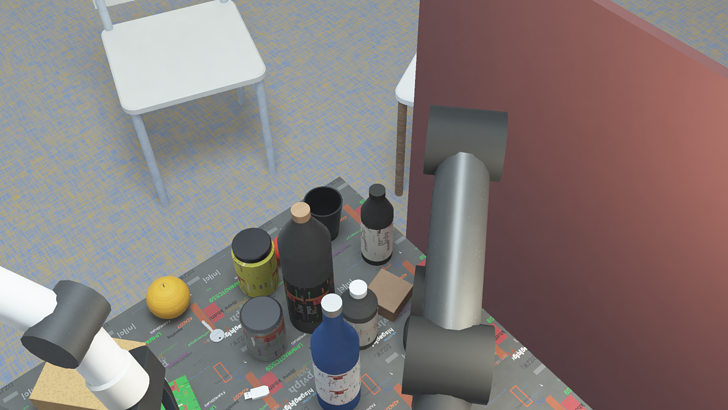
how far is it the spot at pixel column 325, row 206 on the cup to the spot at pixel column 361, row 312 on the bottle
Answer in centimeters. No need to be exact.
31cm
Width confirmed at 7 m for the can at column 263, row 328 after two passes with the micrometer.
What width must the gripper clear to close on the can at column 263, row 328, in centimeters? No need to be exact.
It looks closer to 7cm, so I'd double-check that 7 m.
